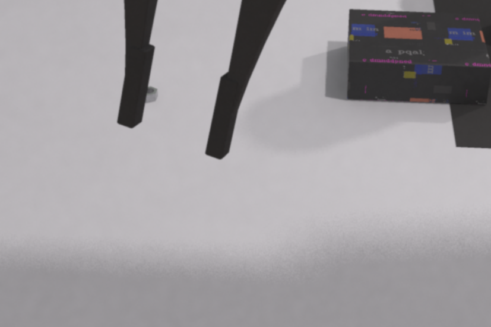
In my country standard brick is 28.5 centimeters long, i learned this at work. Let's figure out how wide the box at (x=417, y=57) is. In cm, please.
8.5 centimeters
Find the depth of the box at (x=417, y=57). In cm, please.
57.7 centimeters
